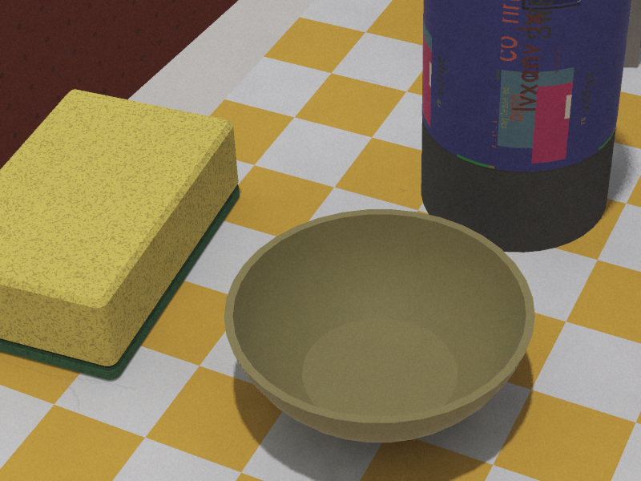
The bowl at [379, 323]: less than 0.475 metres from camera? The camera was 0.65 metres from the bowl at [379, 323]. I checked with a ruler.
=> no
